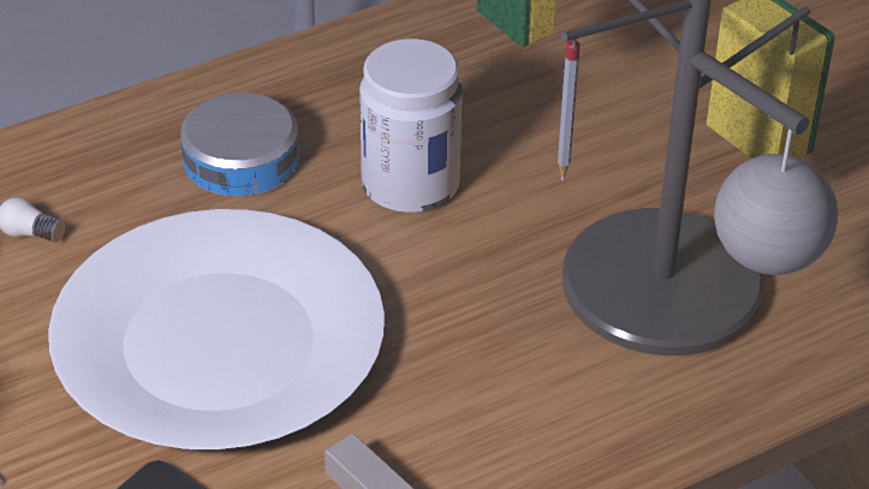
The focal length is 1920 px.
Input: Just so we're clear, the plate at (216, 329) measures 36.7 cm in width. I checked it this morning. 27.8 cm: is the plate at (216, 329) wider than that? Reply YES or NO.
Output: YES
